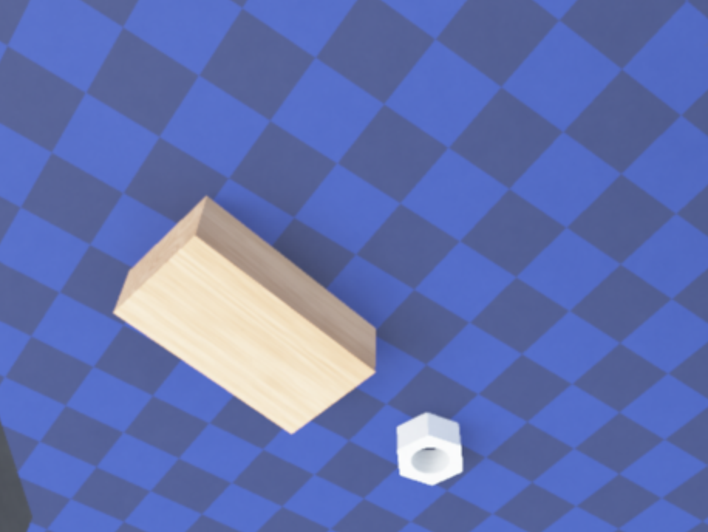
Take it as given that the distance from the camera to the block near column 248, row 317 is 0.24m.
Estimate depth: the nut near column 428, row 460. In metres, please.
0.29m
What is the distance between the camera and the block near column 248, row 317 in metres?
0.24m
